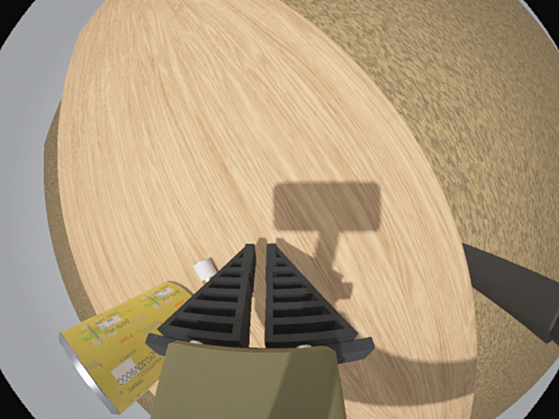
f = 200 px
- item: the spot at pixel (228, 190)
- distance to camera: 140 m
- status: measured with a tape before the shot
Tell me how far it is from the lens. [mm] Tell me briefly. That 140 m doesn't fit this picture. I'd estimate 143 mm.
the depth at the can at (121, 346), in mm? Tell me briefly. About 73 mm from the camera.
